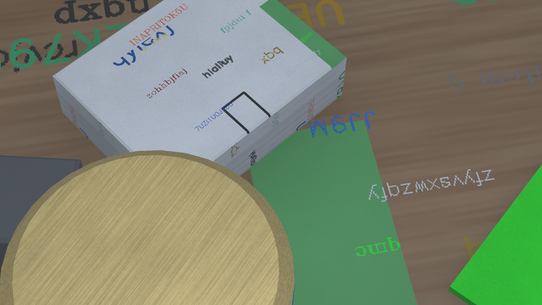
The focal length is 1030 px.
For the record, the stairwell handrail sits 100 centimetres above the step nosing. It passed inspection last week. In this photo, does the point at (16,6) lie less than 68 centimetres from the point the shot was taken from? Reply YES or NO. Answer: YES
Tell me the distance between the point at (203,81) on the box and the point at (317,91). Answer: 4.5 centimetres
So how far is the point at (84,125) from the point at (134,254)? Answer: 14.9 centimetres
